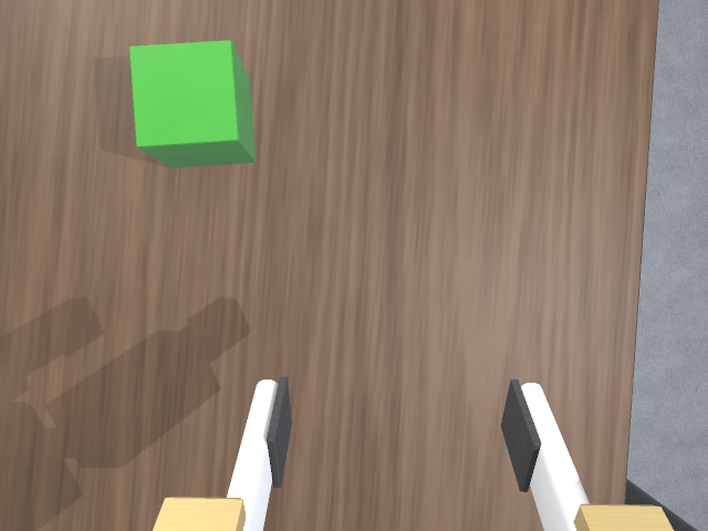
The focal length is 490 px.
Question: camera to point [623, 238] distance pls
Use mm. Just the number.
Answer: 325

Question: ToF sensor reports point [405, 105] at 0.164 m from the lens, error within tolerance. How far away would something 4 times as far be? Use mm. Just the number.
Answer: 656

